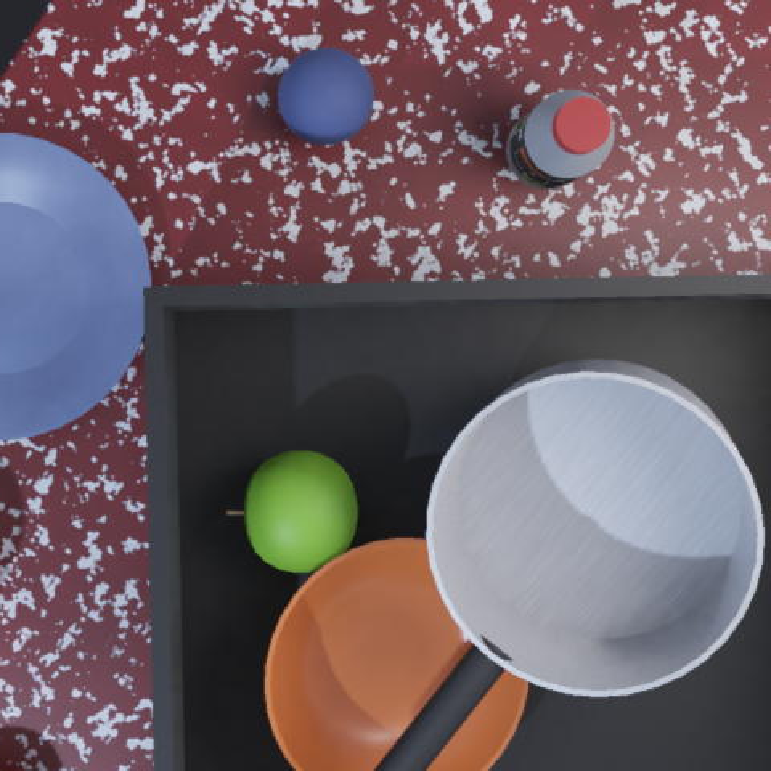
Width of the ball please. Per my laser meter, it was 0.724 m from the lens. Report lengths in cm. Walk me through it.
Distance ≈ 72.4 cm (your figure)
Edges: (278, 96), (373, 96)
Size in pixels = 373 - 278 = 95 px
Focal length ≈ 1560 px
Actual size = distance · size in pixels / focal length = 72.4 · 95 / 1560 = 4.4 cm
